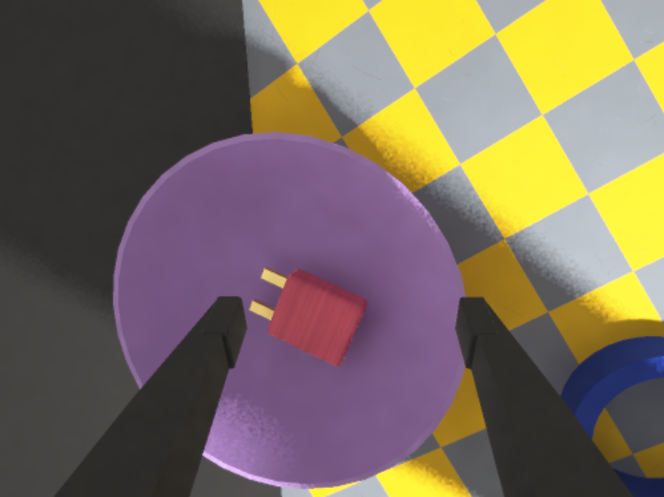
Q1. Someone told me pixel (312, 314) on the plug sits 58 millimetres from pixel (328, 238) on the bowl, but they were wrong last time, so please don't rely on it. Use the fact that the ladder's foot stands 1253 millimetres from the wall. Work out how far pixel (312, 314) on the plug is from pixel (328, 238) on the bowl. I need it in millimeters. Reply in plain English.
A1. About 45 millimetres.

